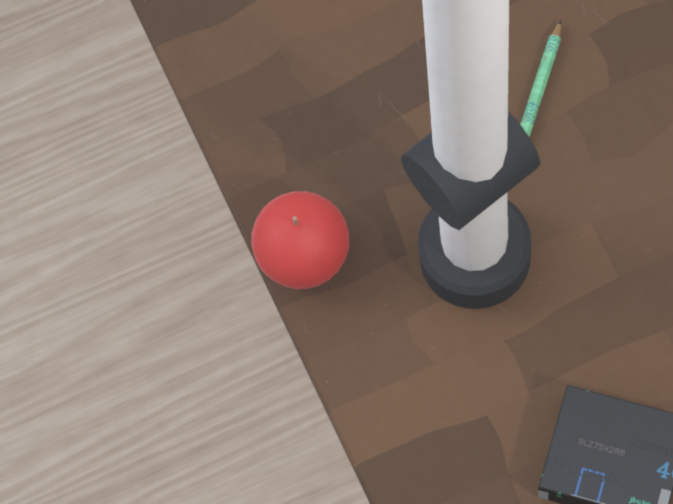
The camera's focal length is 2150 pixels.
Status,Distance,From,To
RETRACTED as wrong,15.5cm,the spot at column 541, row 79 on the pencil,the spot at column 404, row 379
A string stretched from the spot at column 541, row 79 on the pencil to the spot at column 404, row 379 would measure 22.7cm.
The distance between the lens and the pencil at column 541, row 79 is 144.2cm.
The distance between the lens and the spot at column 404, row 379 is 138.5cm.
